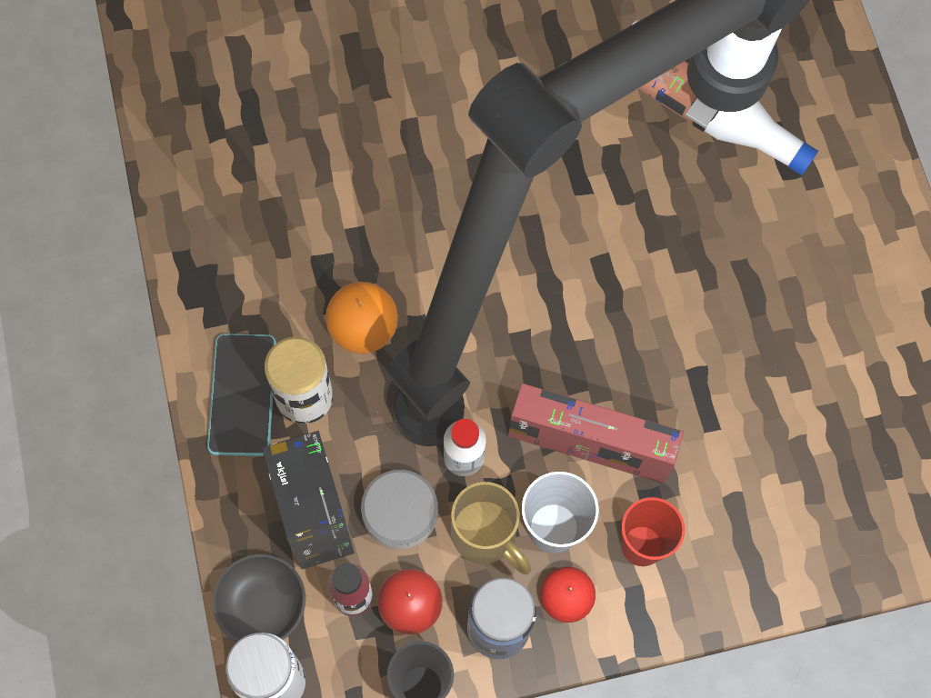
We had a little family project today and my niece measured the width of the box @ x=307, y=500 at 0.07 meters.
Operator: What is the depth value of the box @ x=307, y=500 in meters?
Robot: 1.71 meters
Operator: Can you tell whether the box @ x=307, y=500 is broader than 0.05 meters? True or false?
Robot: True
